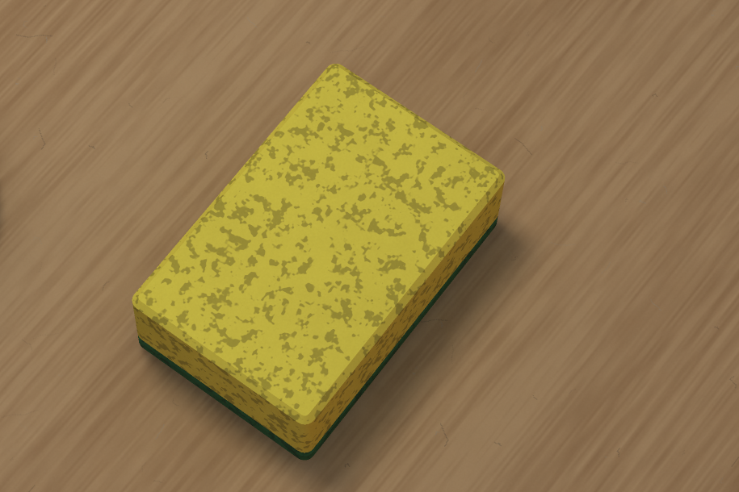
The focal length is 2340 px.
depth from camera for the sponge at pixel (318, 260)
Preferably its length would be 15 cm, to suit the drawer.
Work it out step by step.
Physical size ≈ 10.9 cm
Edge pixels: (208, 394), (425, 121)
Size in the image = sqrt((425 - 208)^2 + (394 - 121)^2) = 349 px
Distance from the camera = focal length * physical size / size in the image = 2340 * 10.9 / 349 = 73.1 cm
